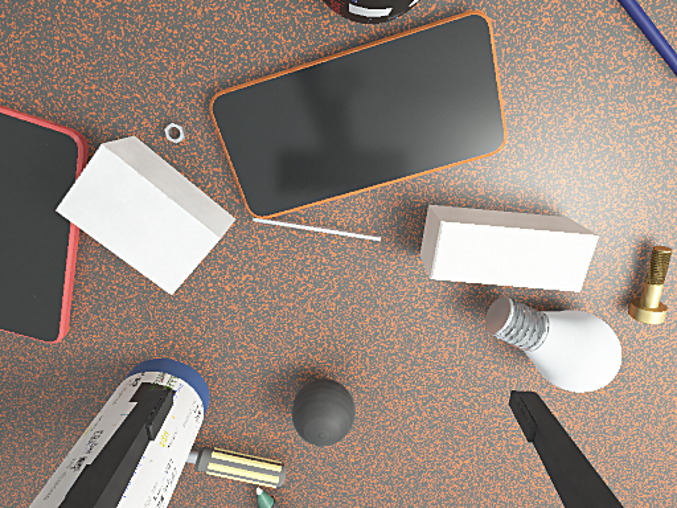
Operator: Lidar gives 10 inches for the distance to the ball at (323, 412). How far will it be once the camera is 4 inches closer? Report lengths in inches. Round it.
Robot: That comes to 6 inches.
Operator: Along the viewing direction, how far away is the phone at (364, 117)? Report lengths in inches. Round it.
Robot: Along the camera's viewing axis, the phone at (364, 117) is 9 inches out.
